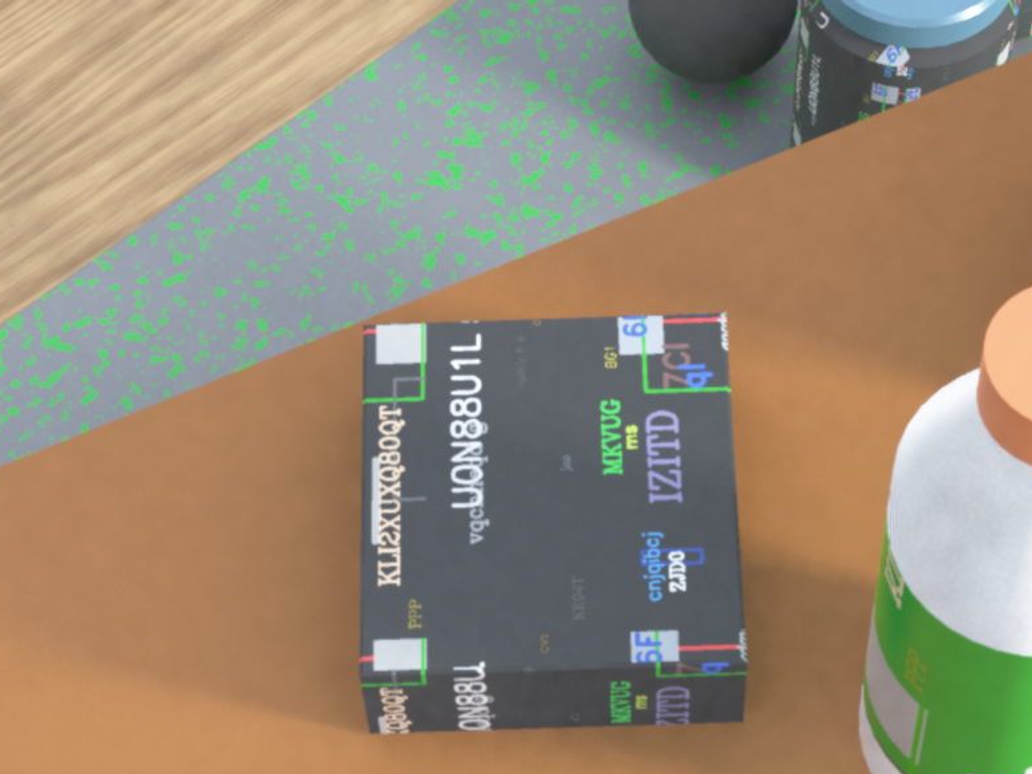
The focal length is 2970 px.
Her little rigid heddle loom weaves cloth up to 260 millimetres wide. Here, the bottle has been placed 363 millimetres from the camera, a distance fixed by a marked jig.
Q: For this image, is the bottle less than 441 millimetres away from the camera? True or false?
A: true
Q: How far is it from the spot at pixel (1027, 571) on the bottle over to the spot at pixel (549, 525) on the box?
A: 90 millimetres
